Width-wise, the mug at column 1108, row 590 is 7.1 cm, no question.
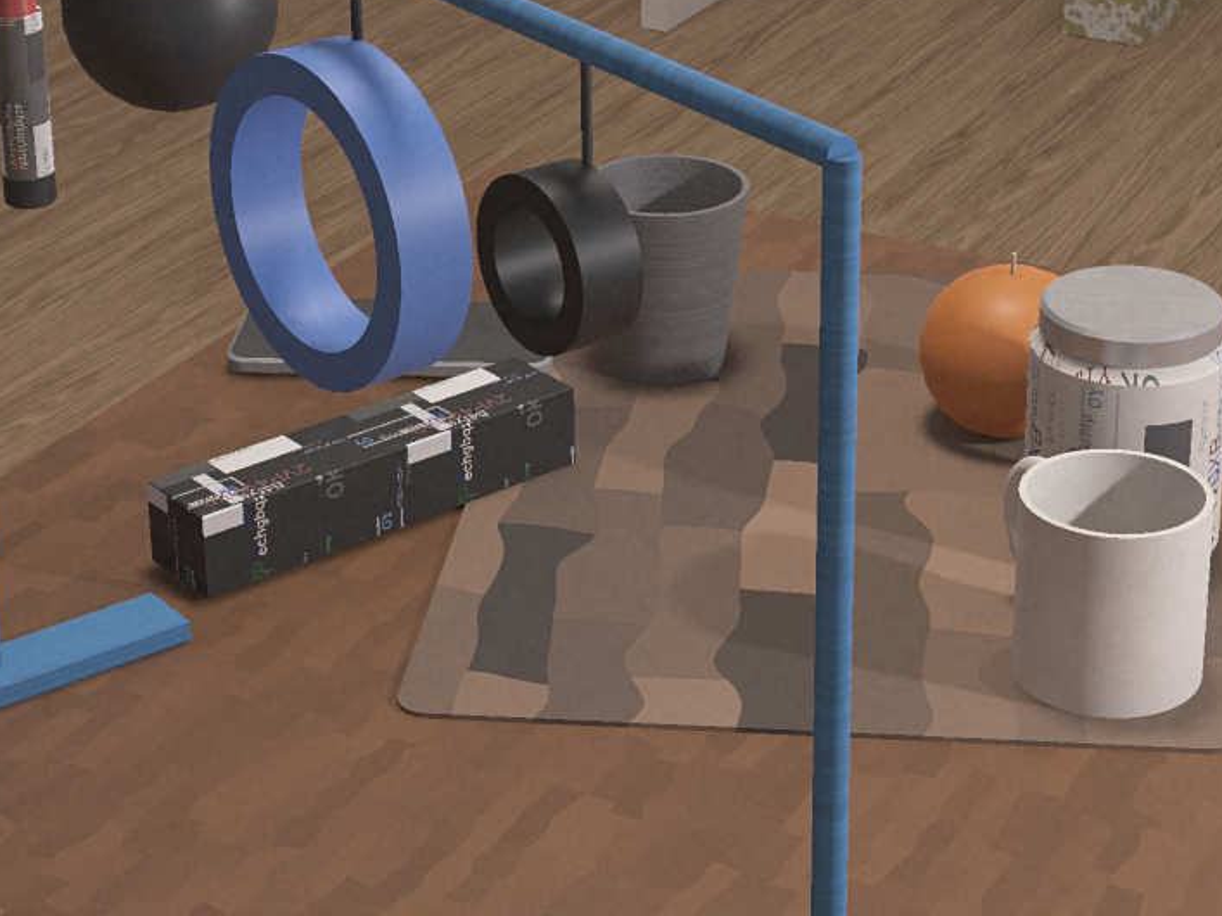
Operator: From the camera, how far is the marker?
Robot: about 103.2 cm
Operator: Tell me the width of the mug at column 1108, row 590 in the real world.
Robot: 7.1 cm
